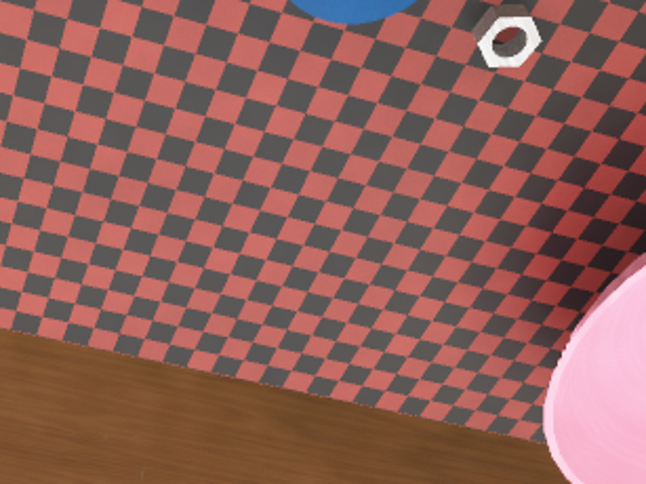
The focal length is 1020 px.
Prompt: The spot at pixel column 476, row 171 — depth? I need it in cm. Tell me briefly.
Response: About 35.8 cm from the camera.

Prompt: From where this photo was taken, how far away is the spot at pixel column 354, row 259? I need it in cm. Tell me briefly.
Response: It's 37.6 cm away.

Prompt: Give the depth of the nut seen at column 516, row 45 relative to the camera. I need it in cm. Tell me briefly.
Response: Depth: 32.5 cm.

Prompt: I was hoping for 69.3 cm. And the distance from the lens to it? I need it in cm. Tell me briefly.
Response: Somewhere near 32.5 cm.

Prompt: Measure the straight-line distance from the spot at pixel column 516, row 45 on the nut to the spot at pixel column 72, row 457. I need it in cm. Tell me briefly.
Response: Somewhere around 43.7 cm.

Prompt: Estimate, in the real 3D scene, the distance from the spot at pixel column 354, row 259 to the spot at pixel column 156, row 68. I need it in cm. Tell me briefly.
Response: My estimate is 10.6 cm.

